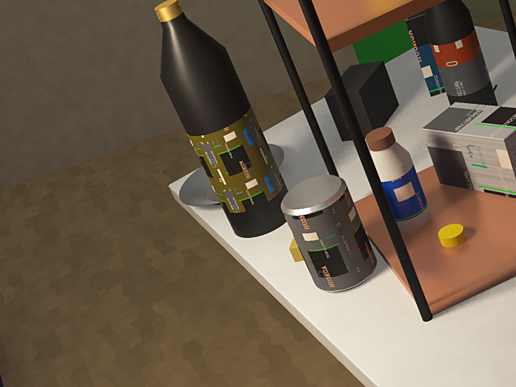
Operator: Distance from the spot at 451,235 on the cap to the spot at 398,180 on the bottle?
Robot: 0.084 metres
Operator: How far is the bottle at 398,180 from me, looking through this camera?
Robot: 0.963 metres
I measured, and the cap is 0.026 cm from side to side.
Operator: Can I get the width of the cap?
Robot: I think there's been a mix-up: it looks like 0.026 metres, not 0.026 cm.
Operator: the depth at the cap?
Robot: 0.931 metres
